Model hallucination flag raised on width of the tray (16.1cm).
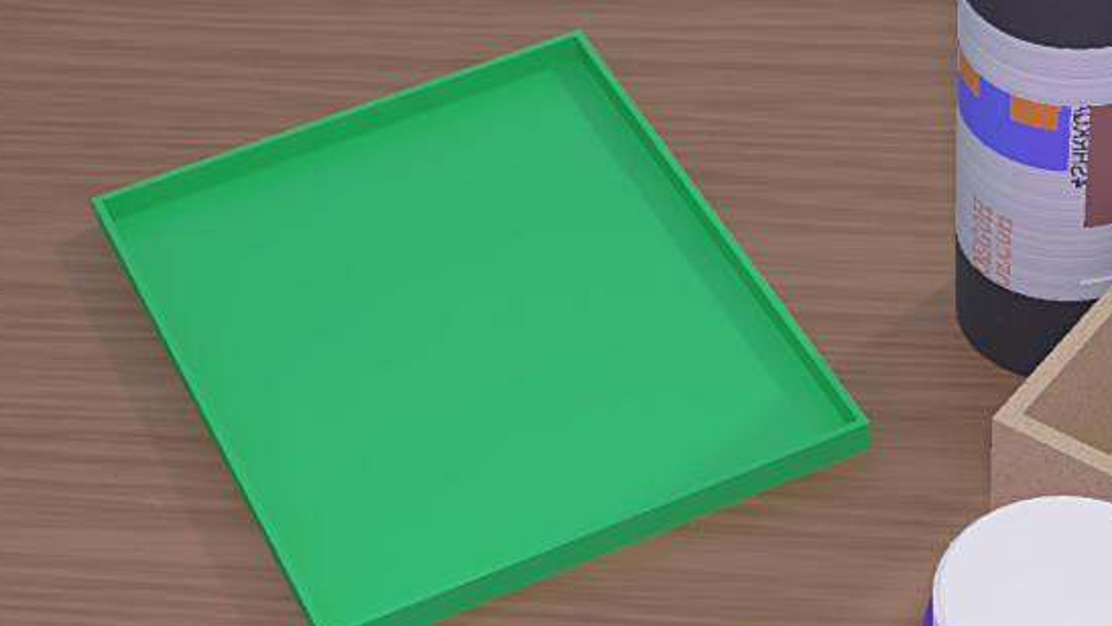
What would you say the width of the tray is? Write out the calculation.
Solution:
Distance ~ 107.3 cm
Endpoints: (208, 432), (724, 226)
Size in pixels = sqrt((724 - 208)**2 + (432 - 226)**2) = 556 px
Focal length ~ 3010 px
Actual size = distance * size in pixels / focal length = 107.3 * 556 / 3010 = 19.8 cm
